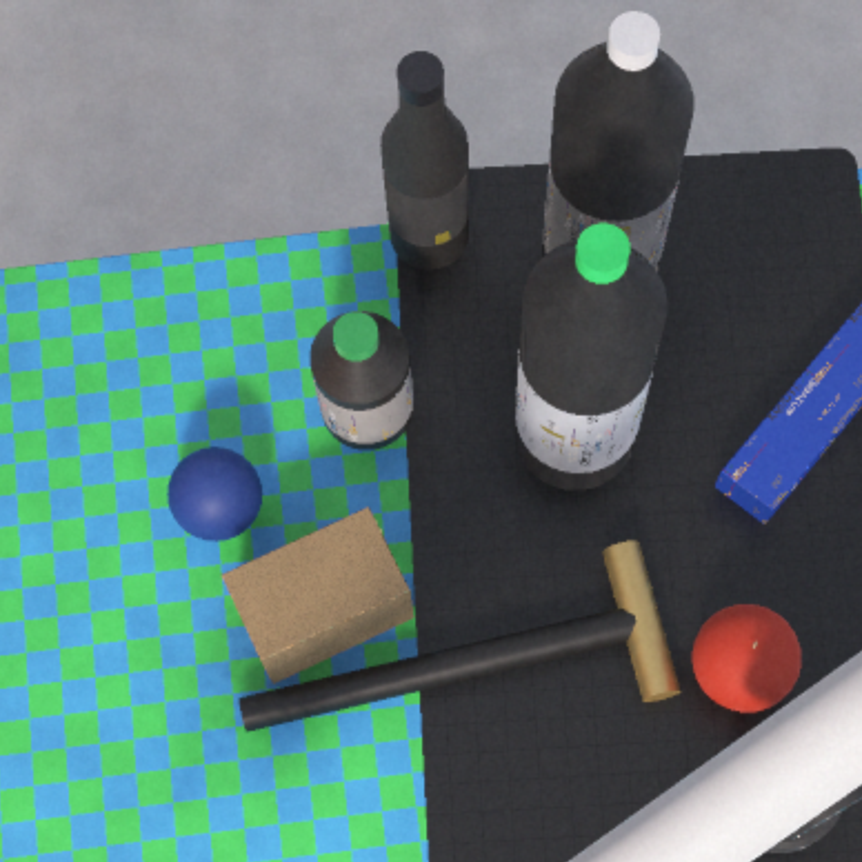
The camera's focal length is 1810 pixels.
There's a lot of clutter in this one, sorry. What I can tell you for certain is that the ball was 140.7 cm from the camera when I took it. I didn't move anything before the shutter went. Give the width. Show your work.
Distance ~ 140.7 cm (from the question)
Endpoints: (167, 494), (261, 494)
Size in pixels = 261 - 167 = 94 px
Actual size = distance * size in pixels / focal length = 140.7 * 94 / 1810 = 7.3 cm
